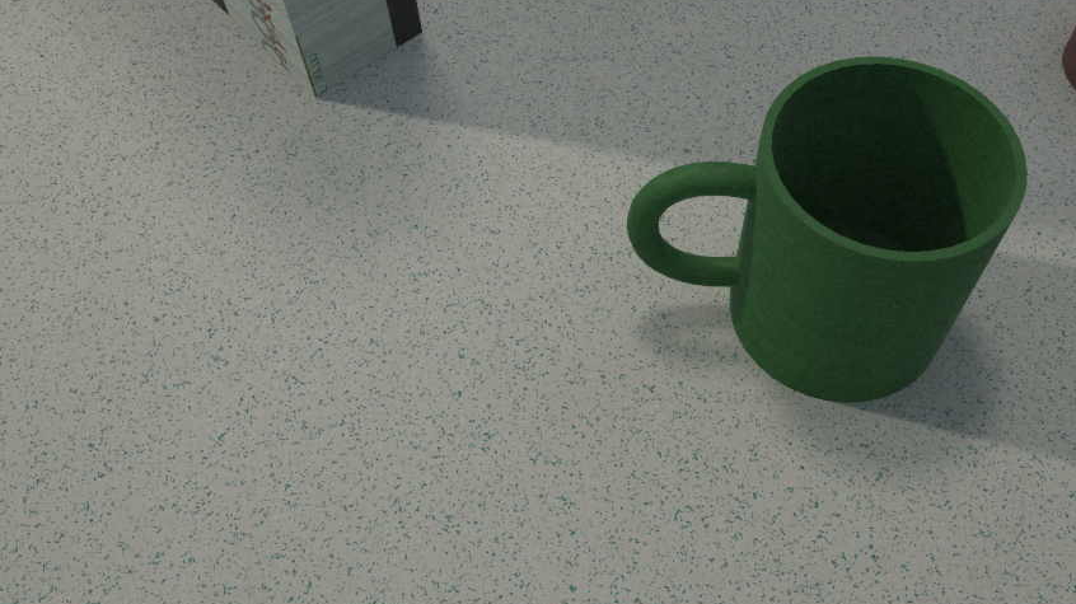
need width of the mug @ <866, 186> 106 mm
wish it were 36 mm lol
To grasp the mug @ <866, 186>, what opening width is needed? 106 mm
